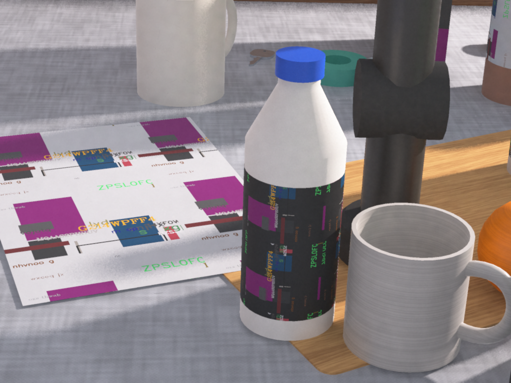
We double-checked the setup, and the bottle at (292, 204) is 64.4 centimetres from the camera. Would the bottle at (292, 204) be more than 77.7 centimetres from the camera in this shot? nope
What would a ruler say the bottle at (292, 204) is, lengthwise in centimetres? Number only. 19
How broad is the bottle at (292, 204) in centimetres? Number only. 6.3
